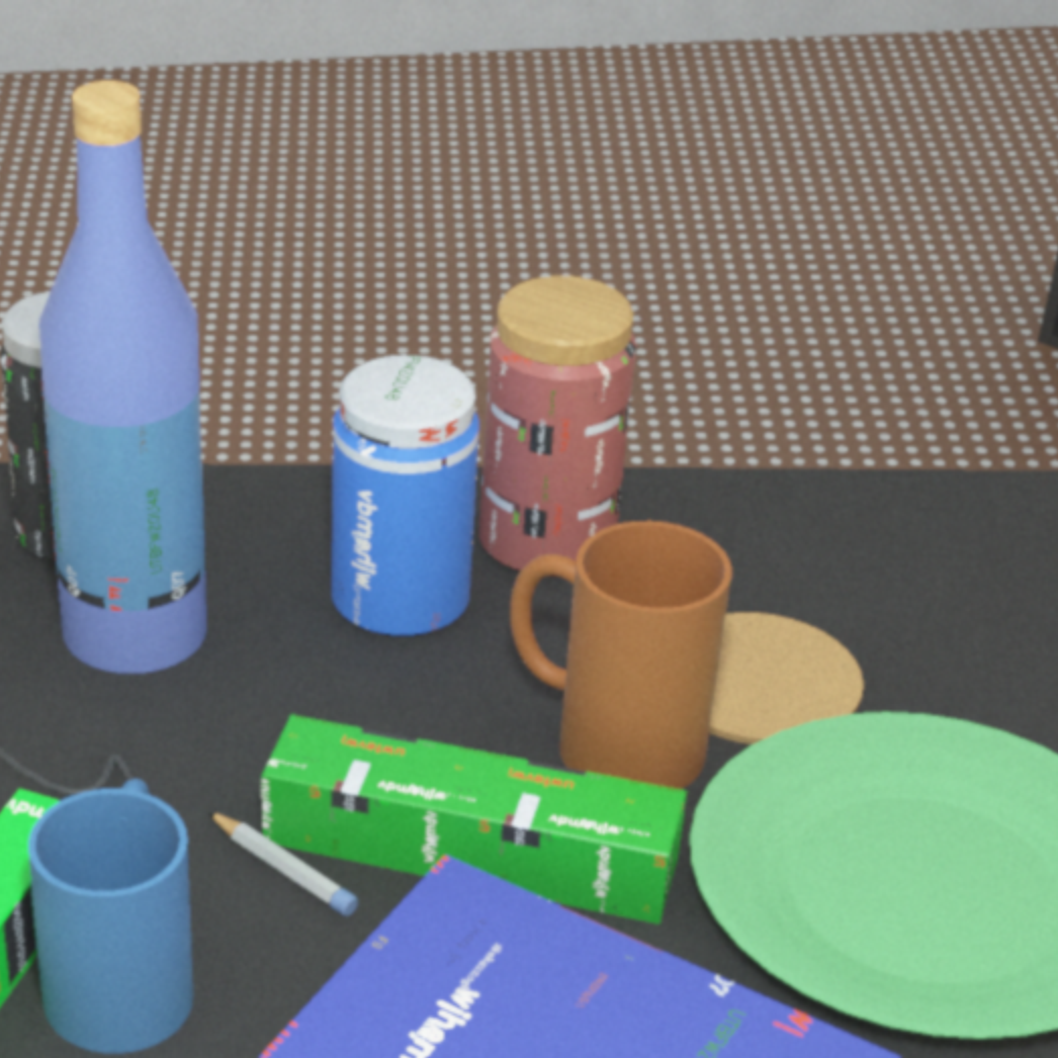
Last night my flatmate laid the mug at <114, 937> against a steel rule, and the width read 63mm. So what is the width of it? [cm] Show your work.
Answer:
Real size = 6.3 cm (your figure)
Answer: 6.3 cm
